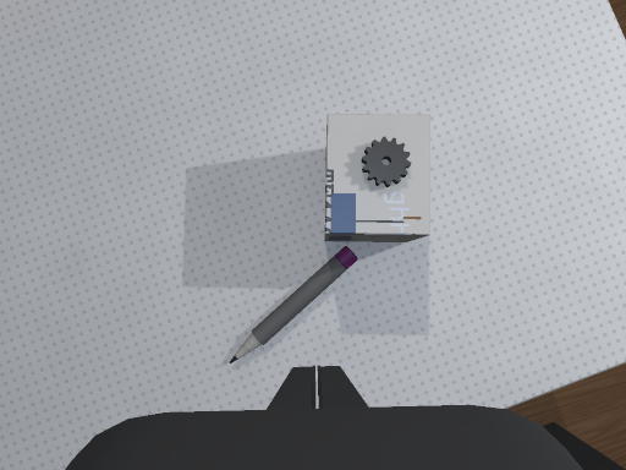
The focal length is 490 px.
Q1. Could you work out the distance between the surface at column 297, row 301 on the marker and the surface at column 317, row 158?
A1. 12.6cm

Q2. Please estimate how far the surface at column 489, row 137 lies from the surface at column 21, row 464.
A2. 49.1cm

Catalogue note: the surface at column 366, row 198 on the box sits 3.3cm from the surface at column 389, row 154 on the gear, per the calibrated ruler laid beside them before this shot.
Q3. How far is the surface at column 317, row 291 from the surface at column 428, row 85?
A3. 20.8cm

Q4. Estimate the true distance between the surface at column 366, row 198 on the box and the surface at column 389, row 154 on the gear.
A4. 3.3cm

